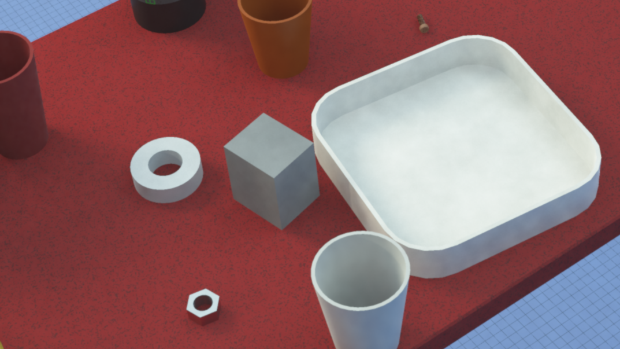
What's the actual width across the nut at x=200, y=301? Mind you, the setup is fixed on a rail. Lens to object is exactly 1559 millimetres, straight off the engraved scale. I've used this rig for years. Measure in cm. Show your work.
Distance from the camera ≈ 155.9 cm (given)
Edges: (187, 314), (220, 301)
Span in the image = √((220 − 187)² + (314 − 301)²) = 35 px
Focal length ≈ 1390 px
Real span = distance from the camera × span in the image ÷ focal length = 155.9 × 35 ÷ 1390 = 3.9 cm
